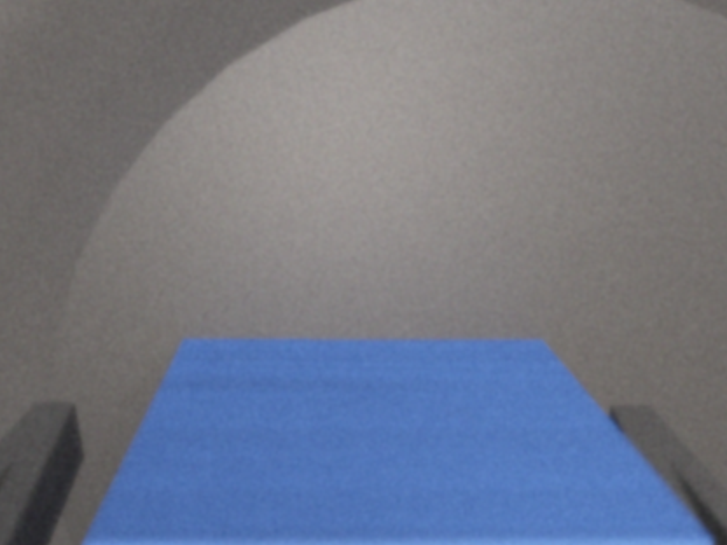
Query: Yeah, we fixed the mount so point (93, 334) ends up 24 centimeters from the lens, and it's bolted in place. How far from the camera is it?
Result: 24 centimeters.
